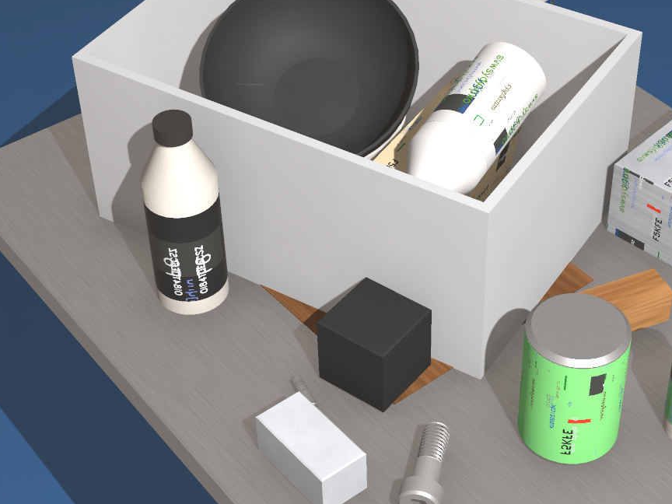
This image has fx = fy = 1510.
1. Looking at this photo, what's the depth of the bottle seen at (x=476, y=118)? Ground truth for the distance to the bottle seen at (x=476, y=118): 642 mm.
642 mm
